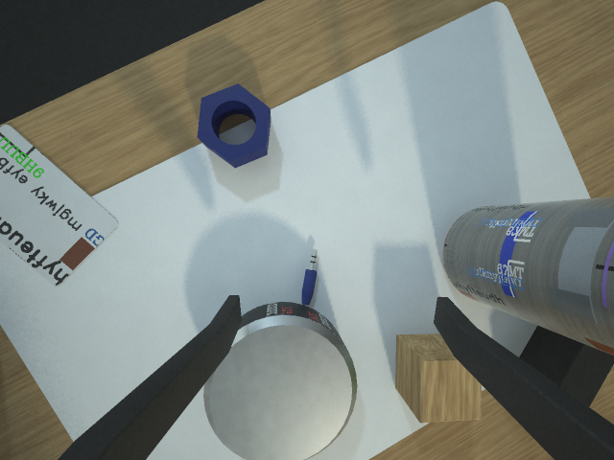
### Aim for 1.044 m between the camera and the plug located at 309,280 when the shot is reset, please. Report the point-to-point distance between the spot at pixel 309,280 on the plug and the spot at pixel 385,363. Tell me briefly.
Approximately 0.081 m.

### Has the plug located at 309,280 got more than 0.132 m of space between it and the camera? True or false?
true

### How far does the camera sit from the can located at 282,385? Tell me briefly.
Around 0.156 m.

